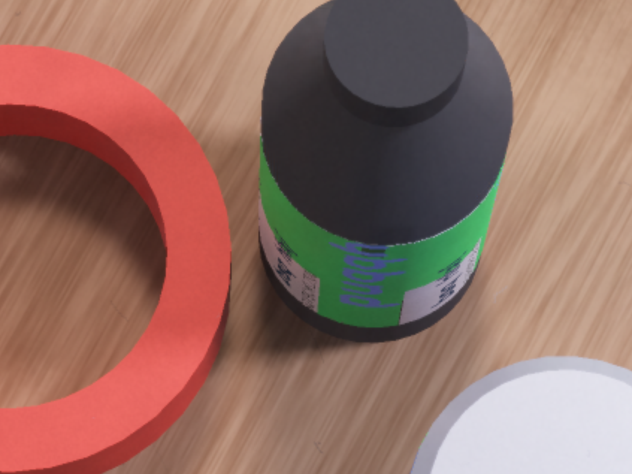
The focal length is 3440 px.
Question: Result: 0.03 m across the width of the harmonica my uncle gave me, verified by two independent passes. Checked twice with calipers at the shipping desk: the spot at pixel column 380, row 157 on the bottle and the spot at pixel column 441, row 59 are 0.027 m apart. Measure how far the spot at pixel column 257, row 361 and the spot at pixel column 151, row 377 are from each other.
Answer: It comes to 0.032 m.

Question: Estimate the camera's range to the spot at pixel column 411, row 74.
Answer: 0.627 m from the camera.

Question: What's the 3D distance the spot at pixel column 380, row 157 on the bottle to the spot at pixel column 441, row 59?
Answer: I get 0.027 m.

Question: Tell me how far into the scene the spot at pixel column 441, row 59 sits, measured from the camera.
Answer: The camera is 0.628 m from the spot at pixel column 441, row 59.

